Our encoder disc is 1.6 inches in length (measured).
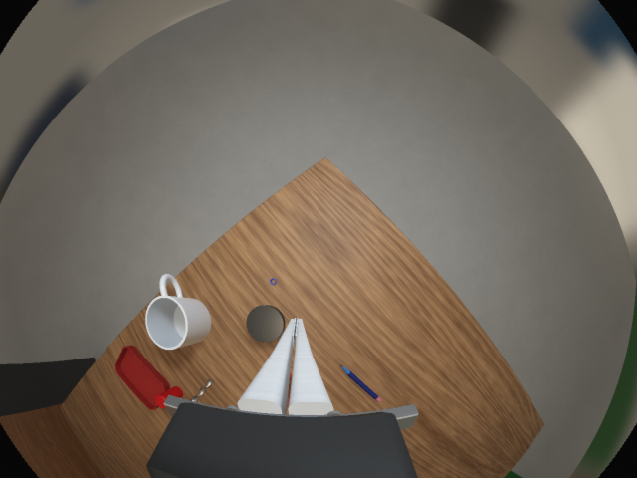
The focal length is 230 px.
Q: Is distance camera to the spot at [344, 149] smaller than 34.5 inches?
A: no
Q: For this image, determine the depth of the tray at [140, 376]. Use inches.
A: Approximately 10.8 inches.
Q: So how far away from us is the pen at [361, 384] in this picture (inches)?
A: Its depth is about 11.6 inches.
